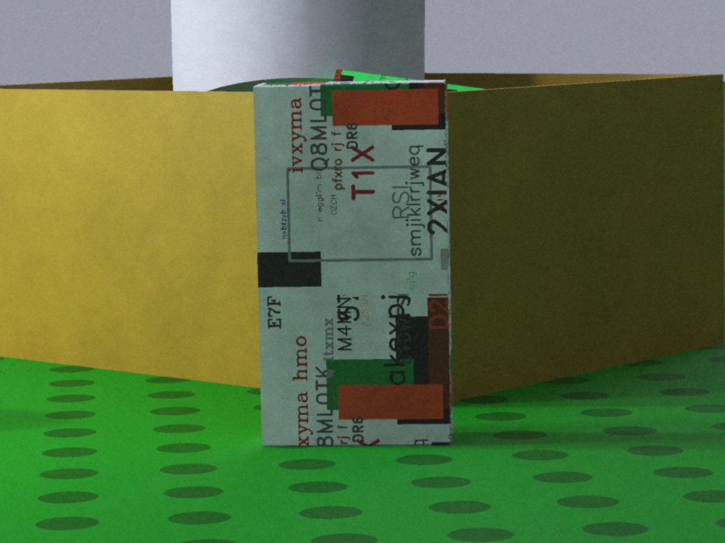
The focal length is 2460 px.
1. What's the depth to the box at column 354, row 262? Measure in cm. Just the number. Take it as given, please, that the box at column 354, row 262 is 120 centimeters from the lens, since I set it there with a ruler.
120
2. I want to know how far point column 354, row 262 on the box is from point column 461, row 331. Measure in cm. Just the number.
16
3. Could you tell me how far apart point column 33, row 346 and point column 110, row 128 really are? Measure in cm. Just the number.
16
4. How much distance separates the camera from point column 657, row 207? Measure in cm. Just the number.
148
